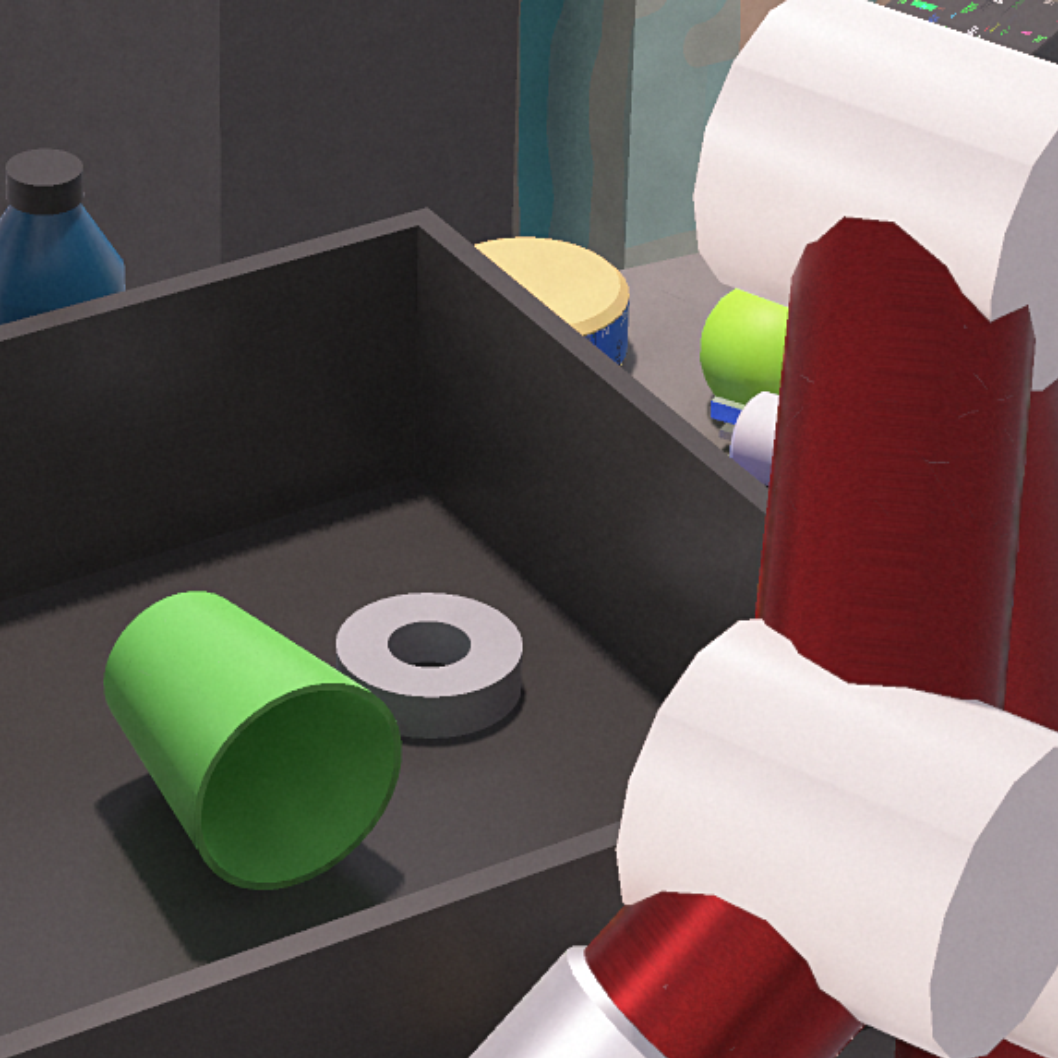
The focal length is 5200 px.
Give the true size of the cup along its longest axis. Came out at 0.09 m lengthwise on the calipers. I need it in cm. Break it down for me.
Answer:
Physical span ≈ 9.0 cm (your figure)
There's nothing to calculate: the length is 9.0 cm.
